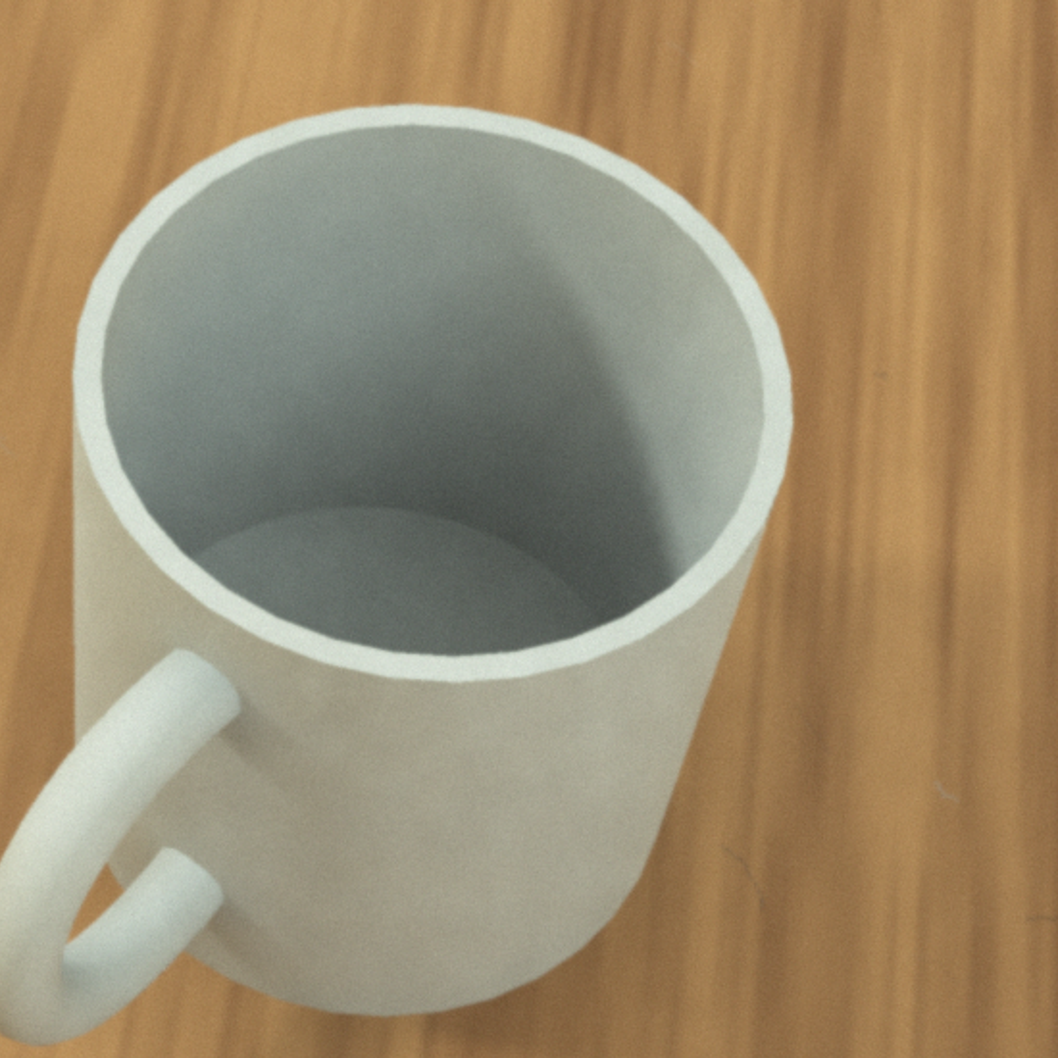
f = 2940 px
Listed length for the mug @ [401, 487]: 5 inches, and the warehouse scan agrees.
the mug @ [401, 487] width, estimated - 3 inches
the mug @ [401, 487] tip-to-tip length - 5 inches
